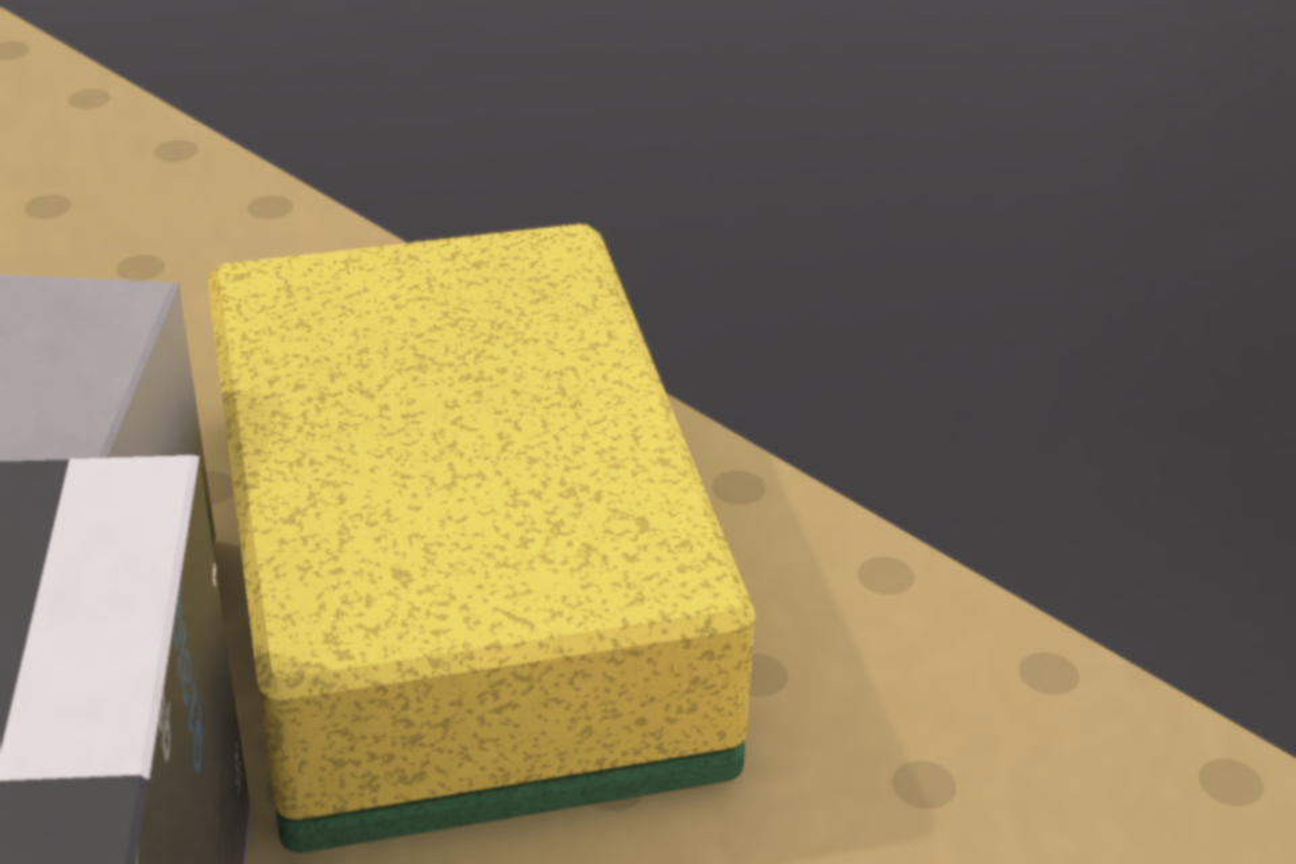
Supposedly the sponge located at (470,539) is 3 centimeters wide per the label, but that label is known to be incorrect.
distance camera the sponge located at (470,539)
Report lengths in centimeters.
Around 28.2 centimeters.
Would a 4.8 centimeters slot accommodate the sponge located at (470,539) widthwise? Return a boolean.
false
